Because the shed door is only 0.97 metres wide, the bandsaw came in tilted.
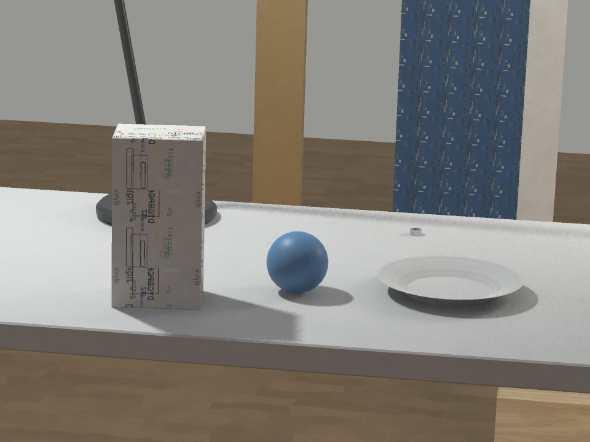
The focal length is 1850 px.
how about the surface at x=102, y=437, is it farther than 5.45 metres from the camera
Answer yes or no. no
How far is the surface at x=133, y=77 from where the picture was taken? approx. 2.23 metres
